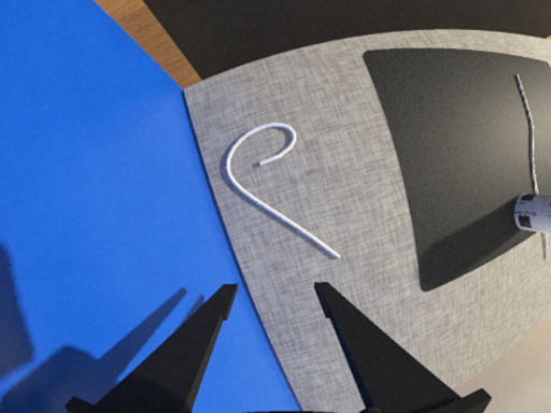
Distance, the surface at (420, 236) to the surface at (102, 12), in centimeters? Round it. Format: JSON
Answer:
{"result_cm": 45}
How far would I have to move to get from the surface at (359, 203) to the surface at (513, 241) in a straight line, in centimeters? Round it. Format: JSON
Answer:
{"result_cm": 34}
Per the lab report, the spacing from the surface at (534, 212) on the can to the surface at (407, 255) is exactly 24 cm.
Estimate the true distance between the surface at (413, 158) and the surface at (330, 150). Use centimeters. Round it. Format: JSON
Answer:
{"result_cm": 11}
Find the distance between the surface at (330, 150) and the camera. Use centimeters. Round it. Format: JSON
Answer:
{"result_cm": 29}
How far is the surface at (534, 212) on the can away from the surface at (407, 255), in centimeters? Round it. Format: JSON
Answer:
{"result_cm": 24}
